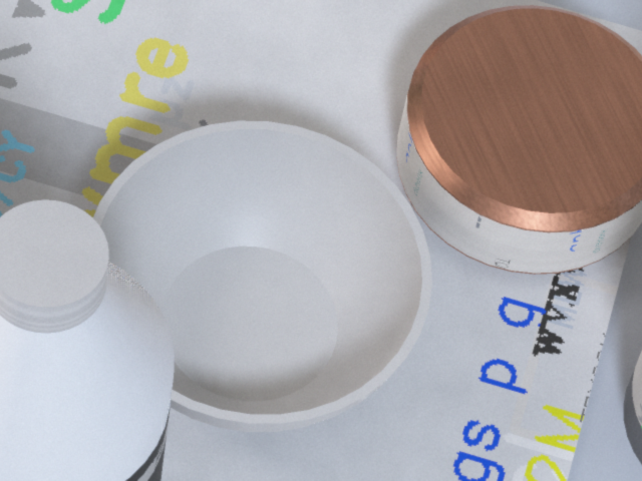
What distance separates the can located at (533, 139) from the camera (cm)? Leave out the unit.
89.8
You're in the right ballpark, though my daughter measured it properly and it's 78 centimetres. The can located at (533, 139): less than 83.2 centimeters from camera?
Yes.
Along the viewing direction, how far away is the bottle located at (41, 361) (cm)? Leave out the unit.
61.4
